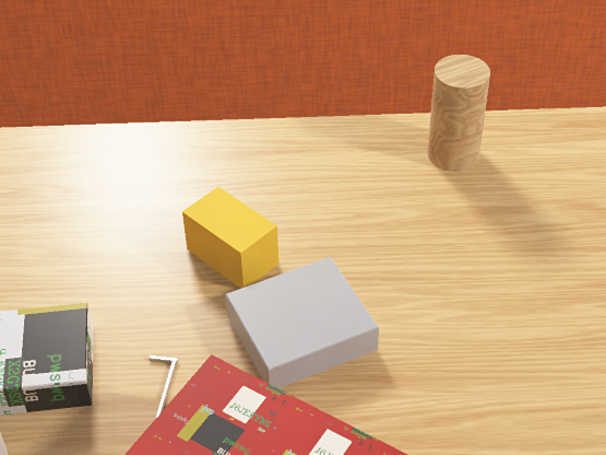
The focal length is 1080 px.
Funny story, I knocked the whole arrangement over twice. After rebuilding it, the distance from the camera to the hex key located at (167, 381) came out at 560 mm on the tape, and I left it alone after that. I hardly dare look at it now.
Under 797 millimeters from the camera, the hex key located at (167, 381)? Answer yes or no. Yes.
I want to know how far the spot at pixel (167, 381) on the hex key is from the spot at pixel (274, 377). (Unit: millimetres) 57 millimeters.
